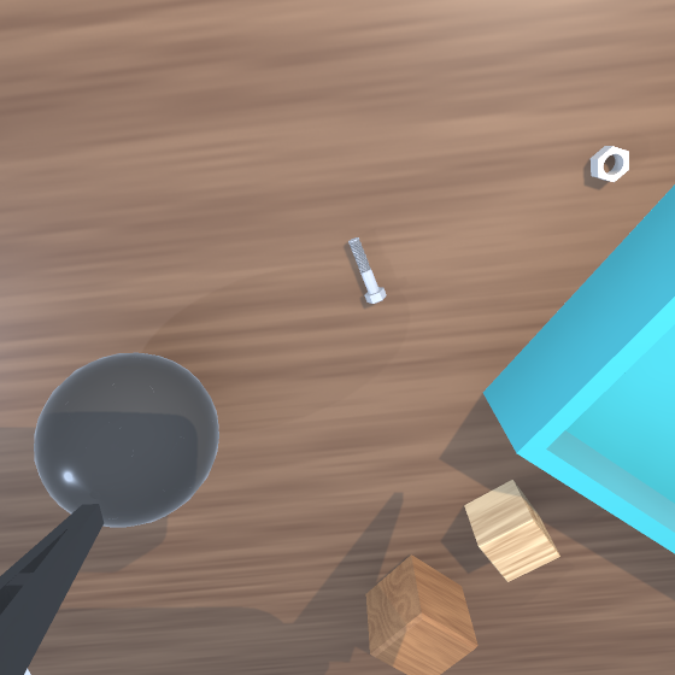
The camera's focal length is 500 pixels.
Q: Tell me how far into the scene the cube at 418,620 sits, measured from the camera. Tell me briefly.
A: Maybe 198 mm.
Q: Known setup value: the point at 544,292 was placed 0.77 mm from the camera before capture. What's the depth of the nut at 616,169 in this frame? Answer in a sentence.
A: The depth is 159 mm.
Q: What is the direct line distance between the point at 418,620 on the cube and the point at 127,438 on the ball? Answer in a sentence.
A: That's roughly 138 mm.
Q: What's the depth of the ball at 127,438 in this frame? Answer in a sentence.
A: It's roughly 140 mm from the lens.
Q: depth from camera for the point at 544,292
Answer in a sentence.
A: Roughly 177 mm. The 0.77 mm figure must have the wrong number or unit.
